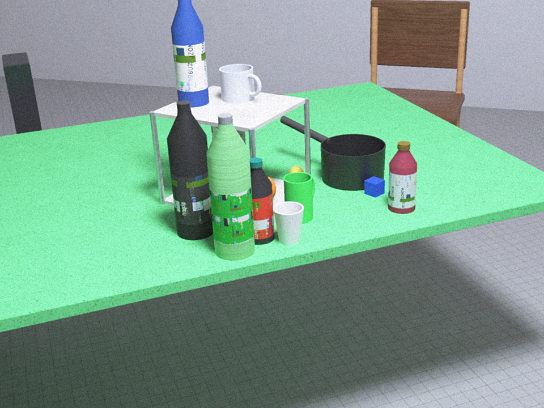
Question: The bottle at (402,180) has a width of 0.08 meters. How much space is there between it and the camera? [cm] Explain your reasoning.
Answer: Real size = 8.0 cm (given)
Endpoints: (389, 177), (416, 178)
Size in the image = √((416 − 389)² + (178 − 177)²) = 27 px
Focal length ≈ 730 px
Distance from the camera = focal length × real size ÷ size in the image = 730 × 8.0 ÷ 27 = 216.3 cm
